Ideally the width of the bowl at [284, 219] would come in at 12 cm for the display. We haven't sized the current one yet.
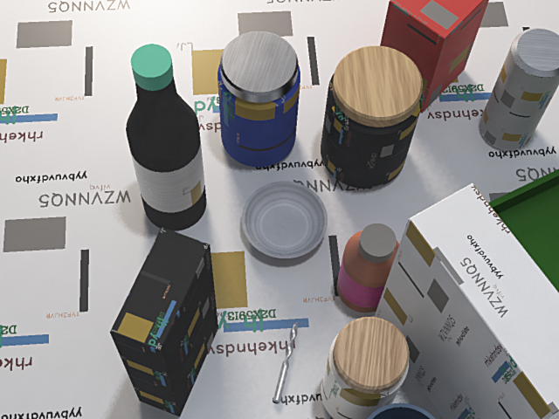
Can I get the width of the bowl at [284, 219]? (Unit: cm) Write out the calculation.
Depth: about 85.2 cm
Edges: (242, 219), (327, 219)
Size in pixels = 327 - 242 = 85 px
Focal length: about 910 px
Physical size = depth * size in pixels / focal length = 85.2 * 85 / 910 = 8.0 cm
